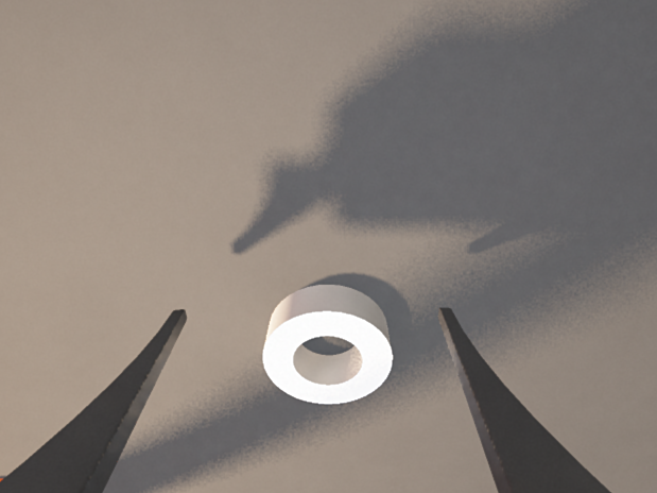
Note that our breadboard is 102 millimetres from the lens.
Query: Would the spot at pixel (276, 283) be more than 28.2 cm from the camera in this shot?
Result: no
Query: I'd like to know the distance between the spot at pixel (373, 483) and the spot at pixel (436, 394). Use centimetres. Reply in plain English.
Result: ~9.5 cm
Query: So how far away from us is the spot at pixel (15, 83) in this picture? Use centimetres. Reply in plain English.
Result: The camera is 13.8 cm from the spot at pixel (15, 83).
